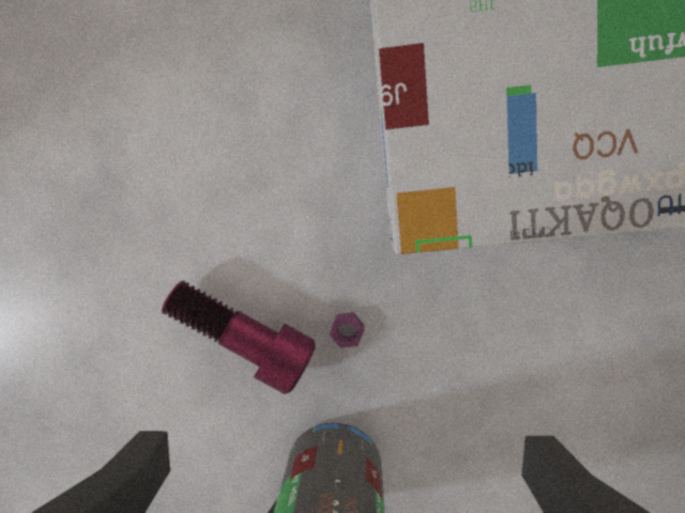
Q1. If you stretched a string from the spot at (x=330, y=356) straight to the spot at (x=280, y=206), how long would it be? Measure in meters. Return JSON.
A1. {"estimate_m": 0.085}

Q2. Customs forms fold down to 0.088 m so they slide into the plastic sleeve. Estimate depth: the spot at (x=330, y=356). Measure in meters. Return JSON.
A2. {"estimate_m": 0.232}

